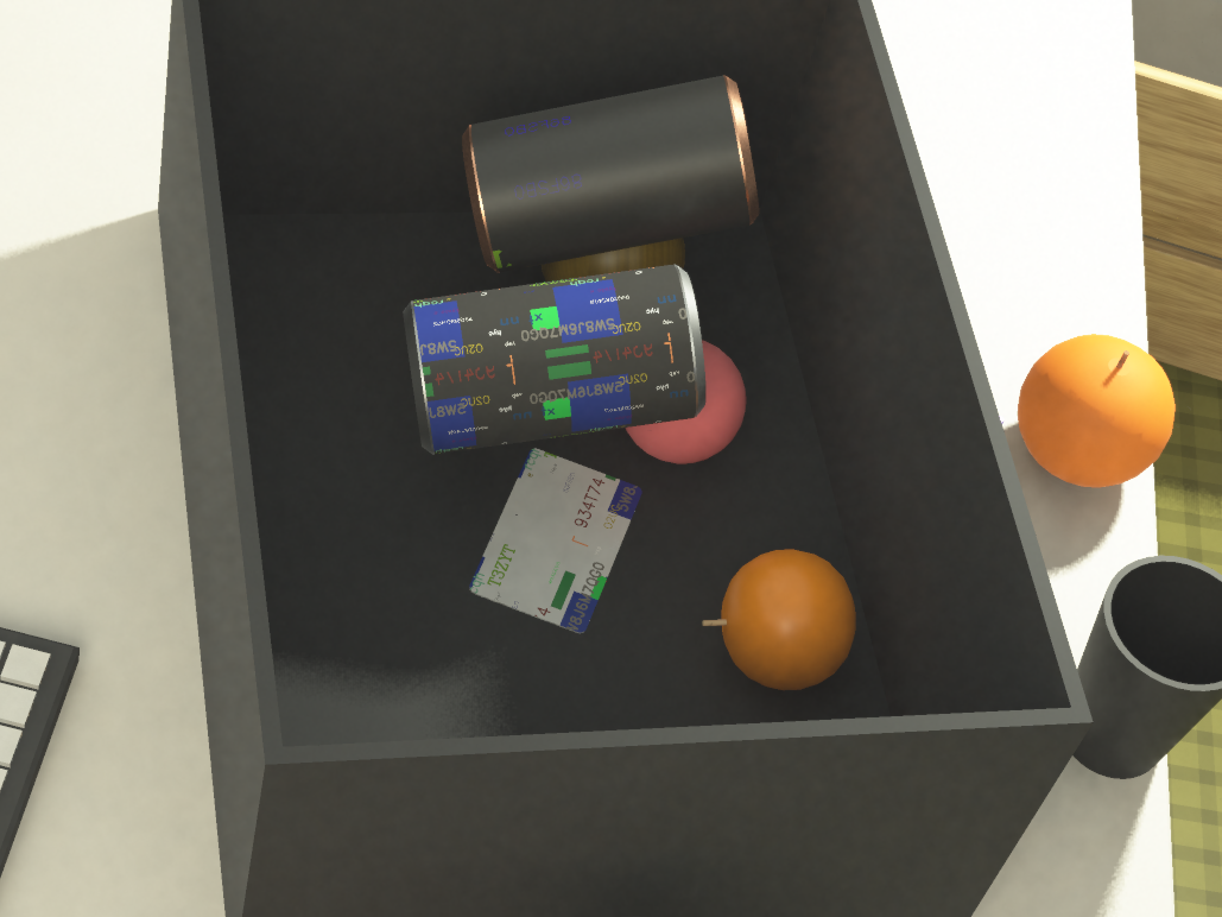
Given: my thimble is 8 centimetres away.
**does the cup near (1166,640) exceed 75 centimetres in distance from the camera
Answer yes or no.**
Yes.

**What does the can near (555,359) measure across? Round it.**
Approx. 6 centimetres.

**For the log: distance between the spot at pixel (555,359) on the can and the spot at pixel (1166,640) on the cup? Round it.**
Approx. 29 centimetres.

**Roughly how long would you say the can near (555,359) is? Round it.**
Approx. 12 centimetres.

